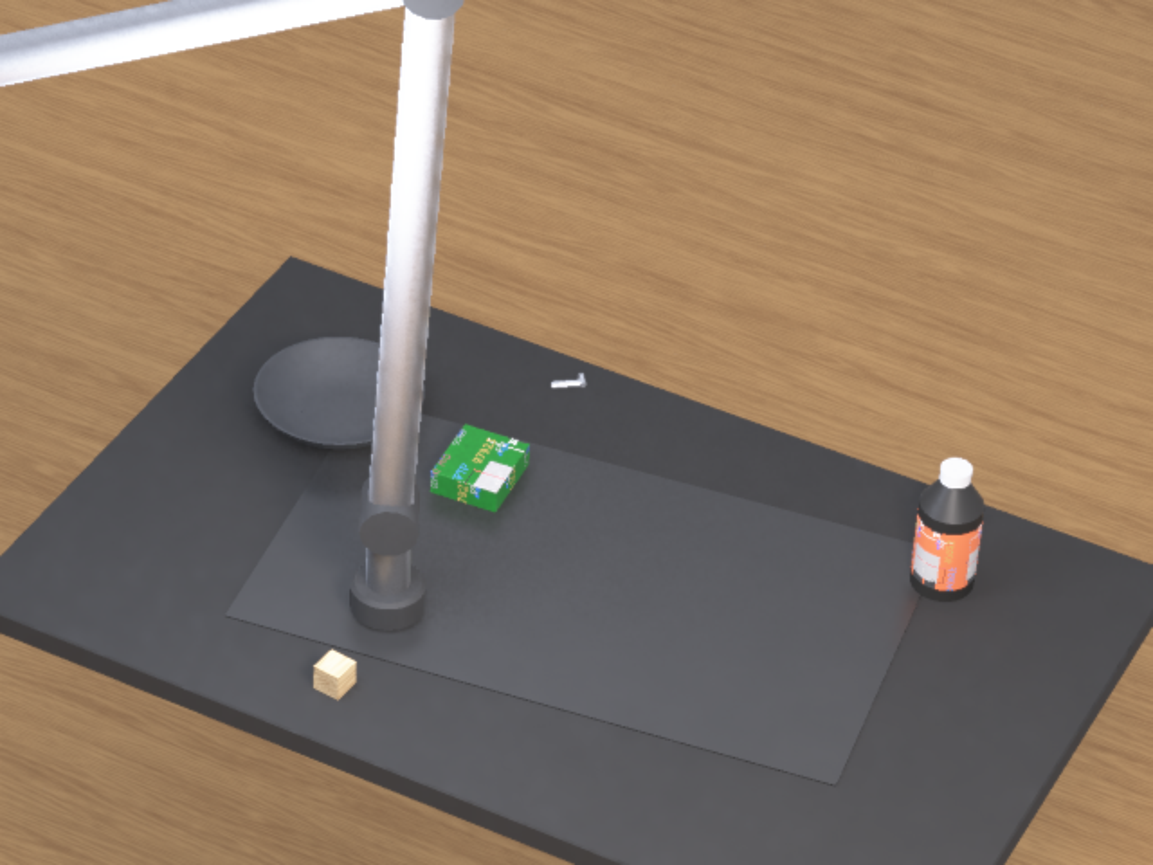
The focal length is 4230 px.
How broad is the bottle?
6 centimeters

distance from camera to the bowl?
430 centimeters

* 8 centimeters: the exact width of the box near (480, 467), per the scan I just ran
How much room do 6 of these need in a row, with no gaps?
48 centimeters

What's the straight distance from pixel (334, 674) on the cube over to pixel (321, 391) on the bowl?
46 centimeters

